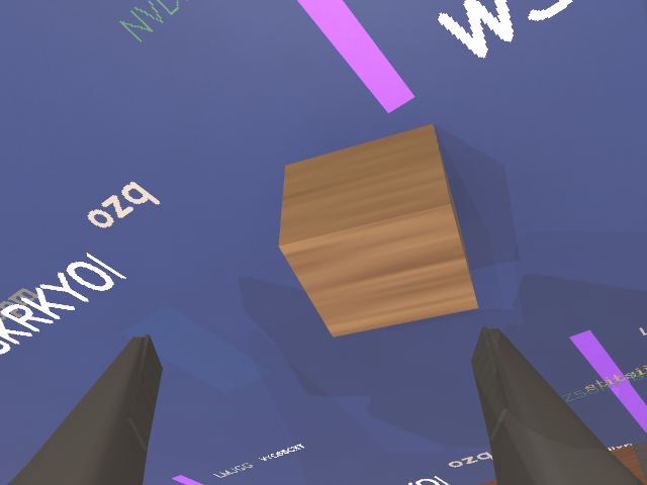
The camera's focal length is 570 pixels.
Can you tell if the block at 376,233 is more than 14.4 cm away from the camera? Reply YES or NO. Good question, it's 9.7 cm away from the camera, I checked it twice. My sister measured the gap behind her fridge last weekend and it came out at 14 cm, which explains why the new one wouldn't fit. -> NO
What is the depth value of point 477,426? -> around 19.5 cm
